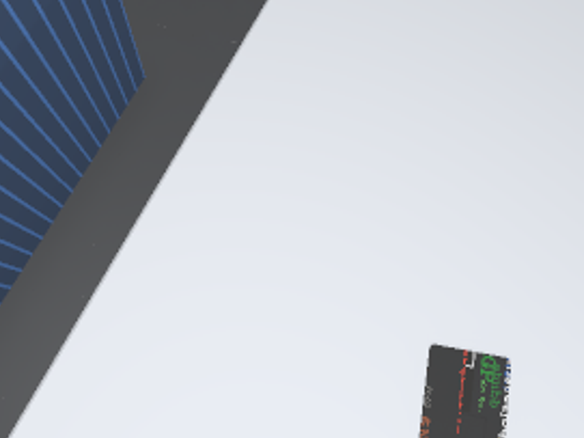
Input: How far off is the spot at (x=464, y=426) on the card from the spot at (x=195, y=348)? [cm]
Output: Approximately 17.2 cm
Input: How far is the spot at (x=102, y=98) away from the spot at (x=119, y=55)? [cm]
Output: Approximately 8.3 cm
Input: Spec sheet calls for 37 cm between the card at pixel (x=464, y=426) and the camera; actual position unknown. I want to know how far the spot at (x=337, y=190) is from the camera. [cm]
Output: Approximately 39.3 cm
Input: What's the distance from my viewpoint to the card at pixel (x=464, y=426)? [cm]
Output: Approximately 37.2 cm
